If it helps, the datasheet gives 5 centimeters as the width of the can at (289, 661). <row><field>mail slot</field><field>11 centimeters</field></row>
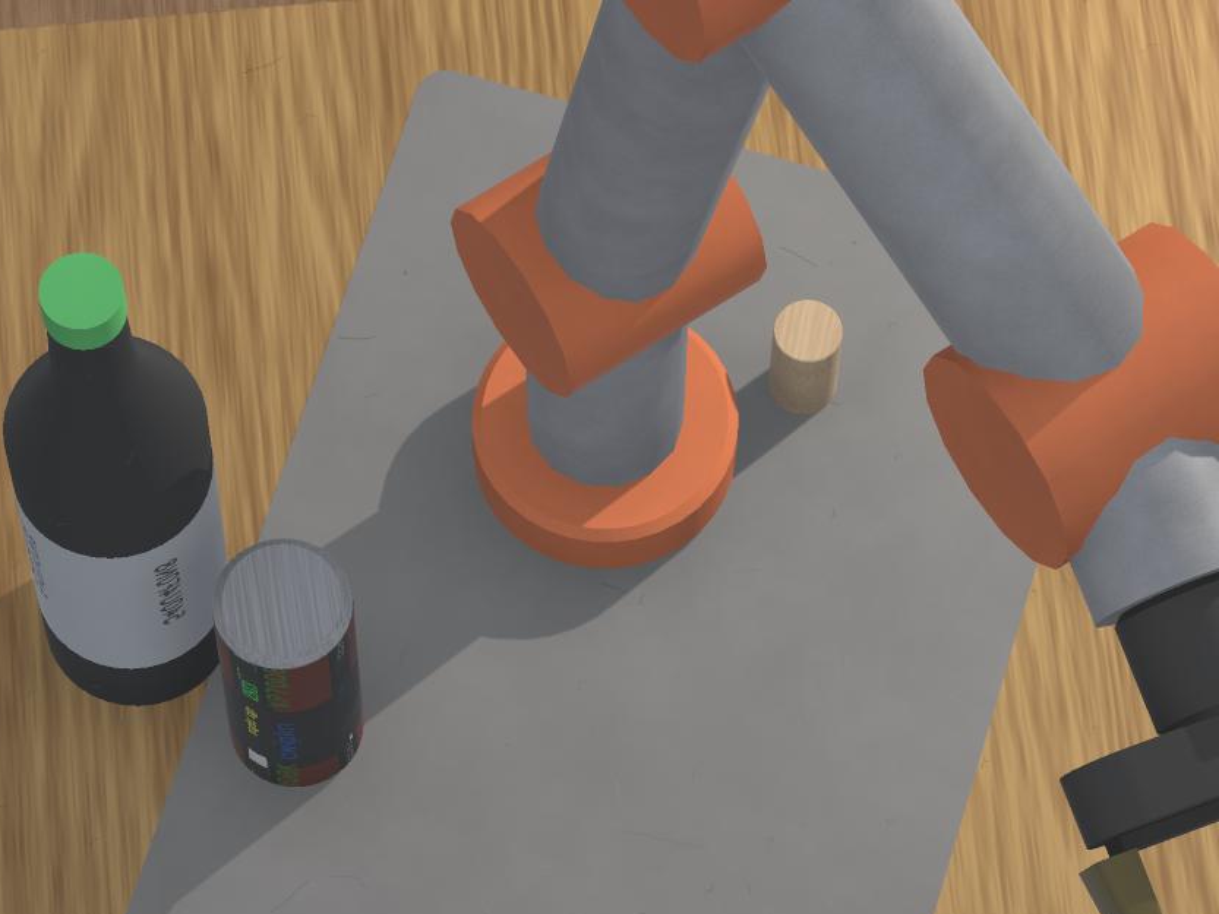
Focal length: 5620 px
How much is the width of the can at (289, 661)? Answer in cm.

5 centimeters

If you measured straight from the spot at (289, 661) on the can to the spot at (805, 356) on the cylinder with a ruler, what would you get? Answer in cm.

26 centimeters

